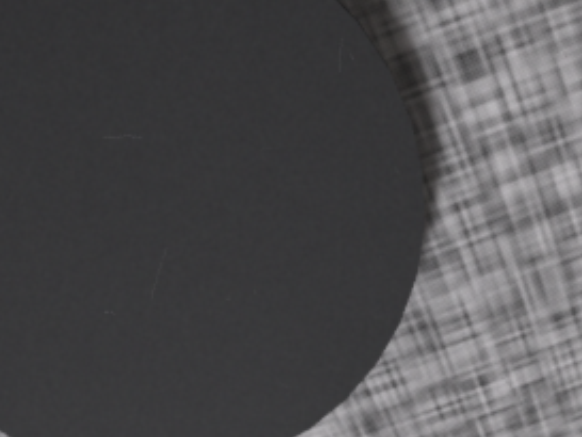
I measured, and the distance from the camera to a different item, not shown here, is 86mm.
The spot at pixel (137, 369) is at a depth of 140mm.
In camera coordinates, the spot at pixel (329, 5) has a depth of 120mm.
